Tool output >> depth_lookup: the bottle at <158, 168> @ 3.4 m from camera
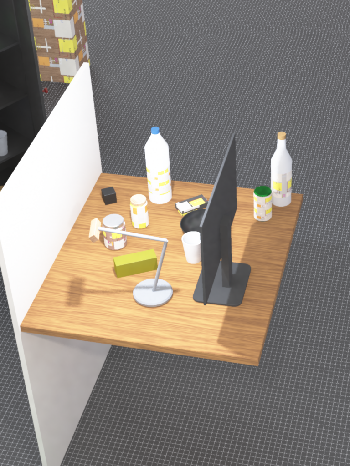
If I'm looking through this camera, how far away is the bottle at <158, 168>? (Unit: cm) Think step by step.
Distance ≈ 340.0 cm (given)
No estimate is needed, so the answer is 340.0 cm.
